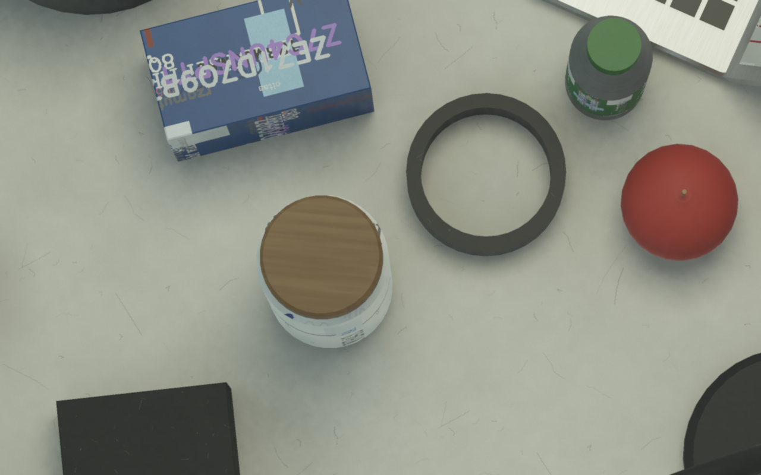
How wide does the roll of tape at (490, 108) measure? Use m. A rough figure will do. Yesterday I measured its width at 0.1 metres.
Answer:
0.1 metres
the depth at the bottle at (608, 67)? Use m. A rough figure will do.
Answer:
2 metres
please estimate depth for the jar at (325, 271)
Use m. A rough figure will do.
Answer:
1.9 metres
